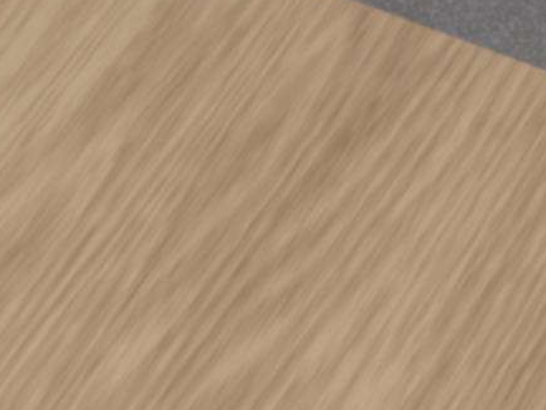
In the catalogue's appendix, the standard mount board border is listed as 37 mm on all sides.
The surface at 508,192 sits 947 mm from the camera.
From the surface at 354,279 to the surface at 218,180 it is 46 mm.
